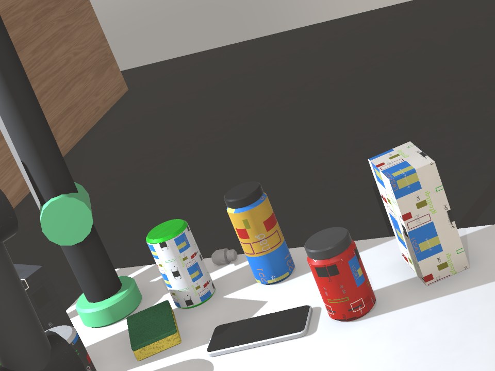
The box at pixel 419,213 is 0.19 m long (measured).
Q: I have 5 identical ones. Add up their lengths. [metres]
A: 0.95 m.
